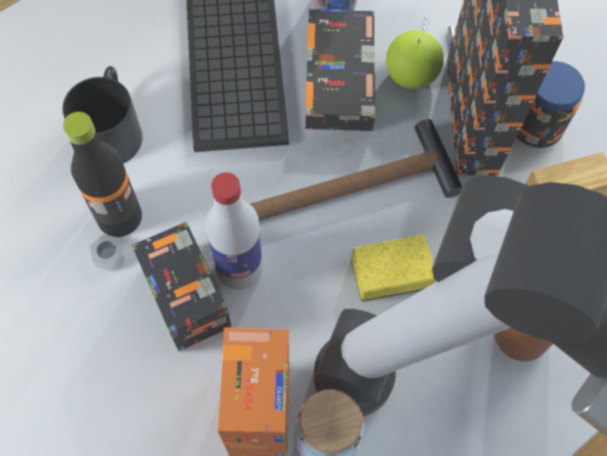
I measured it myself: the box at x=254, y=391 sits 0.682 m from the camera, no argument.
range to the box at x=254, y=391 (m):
0.682
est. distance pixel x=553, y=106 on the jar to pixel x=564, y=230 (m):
0.466
